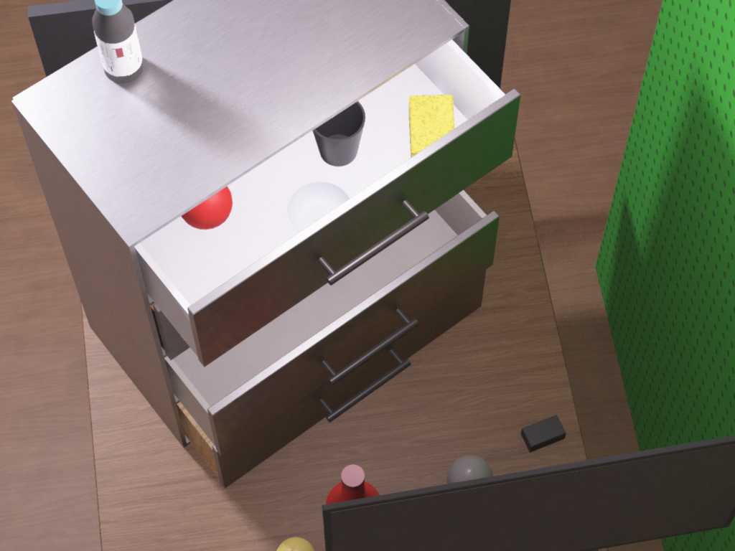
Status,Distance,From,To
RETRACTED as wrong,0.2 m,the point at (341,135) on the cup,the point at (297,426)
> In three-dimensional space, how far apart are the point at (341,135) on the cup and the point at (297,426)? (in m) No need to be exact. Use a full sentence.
The vector from the point at (341,135) on the cup to the point at (297,426) has a length of 0.5 m.
